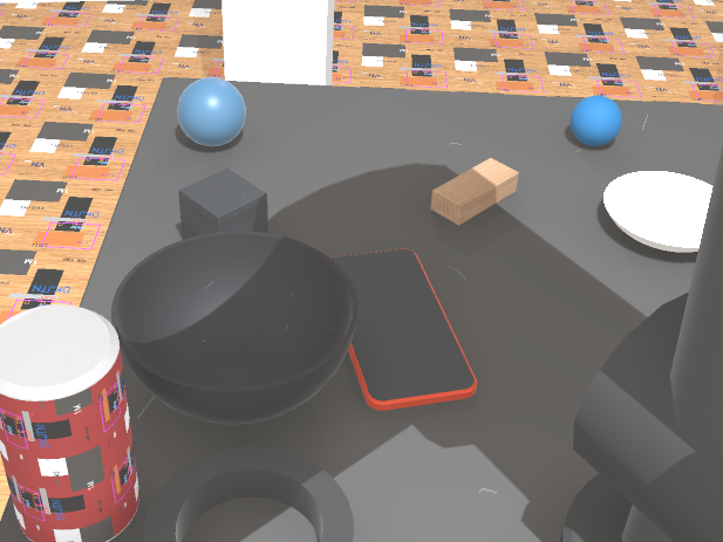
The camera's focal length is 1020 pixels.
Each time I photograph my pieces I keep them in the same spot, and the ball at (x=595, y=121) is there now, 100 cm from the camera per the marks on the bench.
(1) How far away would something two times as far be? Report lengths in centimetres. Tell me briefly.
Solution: It works out to 200 cm.
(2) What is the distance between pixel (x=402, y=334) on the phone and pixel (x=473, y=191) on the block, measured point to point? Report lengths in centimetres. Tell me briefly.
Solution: Pixel (x=402, y=334) on the phone and pixel (x=473, y=191) on the block are 19.3 cm apart.
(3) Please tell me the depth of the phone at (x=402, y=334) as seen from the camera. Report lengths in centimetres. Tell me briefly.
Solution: Along the camera's viewing axis, the phone at (x=402, y=334) is 78.6 cm out.
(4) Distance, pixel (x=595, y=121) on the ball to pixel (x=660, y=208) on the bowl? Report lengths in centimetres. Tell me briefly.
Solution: Pixel (x=595, y=121) on the ball and pixel (x=660, y=208) on the bowl are 11.4 cm apart.
